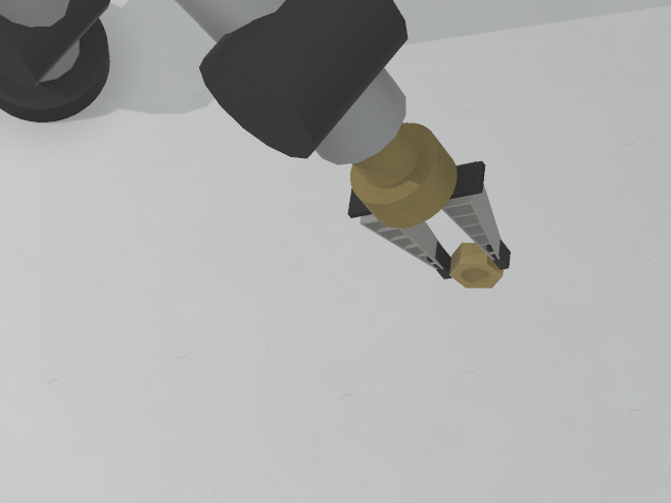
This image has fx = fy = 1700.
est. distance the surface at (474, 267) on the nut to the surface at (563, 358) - 10 inches.
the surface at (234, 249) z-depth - 55 inches.
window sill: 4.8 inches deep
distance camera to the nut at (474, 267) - 46 inches.
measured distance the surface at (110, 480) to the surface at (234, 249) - 8 inches.
